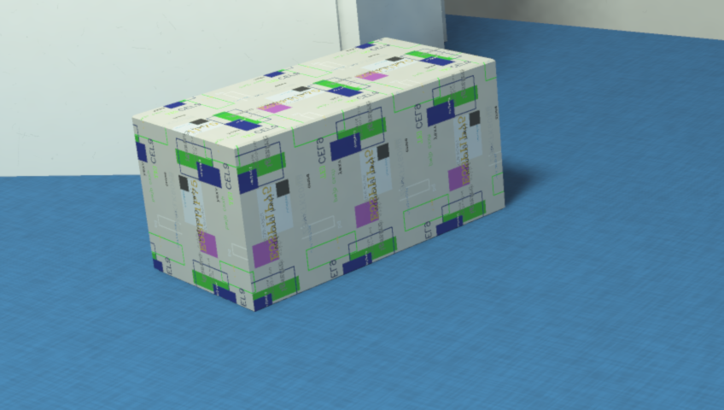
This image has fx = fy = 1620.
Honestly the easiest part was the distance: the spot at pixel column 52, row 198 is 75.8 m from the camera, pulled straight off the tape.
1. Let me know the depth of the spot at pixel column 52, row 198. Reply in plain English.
It looks closer to 75.8 centimeters, so I'd double-check that 75.8 m.
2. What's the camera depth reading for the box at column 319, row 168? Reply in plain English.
The depth is 61.8 centimeters.
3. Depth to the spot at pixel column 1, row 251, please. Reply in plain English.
69.9 centimeters, roughly.
